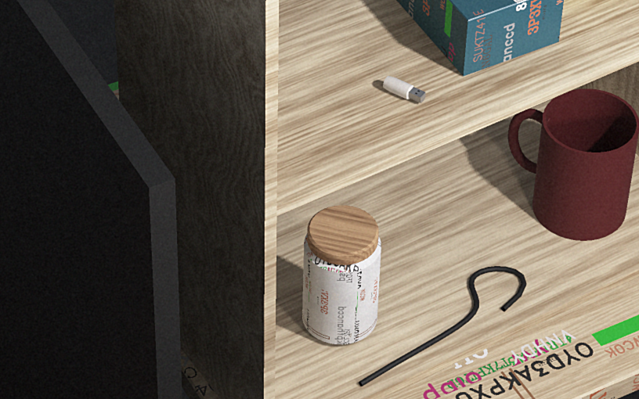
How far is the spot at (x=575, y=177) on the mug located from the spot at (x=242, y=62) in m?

0.5

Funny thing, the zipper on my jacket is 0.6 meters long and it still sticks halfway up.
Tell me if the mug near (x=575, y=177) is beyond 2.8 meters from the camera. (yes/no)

No

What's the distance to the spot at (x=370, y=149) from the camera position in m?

1.9

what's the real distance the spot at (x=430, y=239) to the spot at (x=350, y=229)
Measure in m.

0.2

